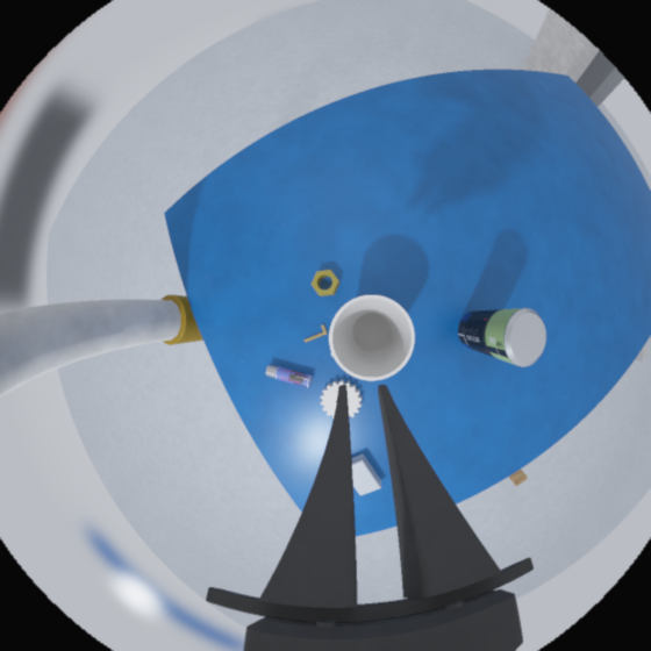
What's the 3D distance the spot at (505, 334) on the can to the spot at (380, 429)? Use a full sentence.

The 3D distance between the spot at (505, 334) on the can and the spot at (380, 429) comes to 22.2 centimetres.

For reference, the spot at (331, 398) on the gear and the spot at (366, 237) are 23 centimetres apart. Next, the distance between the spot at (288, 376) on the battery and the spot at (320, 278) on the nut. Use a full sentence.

The direct distance between the spot at (288, 376) on the battery and the spot at (320, 278) on the nut works out to 14.2 centimetres.

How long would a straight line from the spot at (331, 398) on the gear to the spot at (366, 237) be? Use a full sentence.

The vector from the spot at (331, 398) on the gear to the spot at (366, 237) has a length of 23 centimetres.

